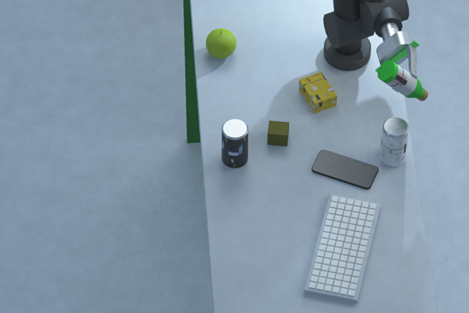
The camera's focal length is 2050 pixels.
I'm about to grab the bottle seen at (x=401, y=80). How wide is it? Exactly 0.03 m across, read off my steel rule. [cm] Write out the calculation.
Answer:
Actual size = 3.0 cm (from the question)
There's nothing to calculate: the width is 3.0 cm.
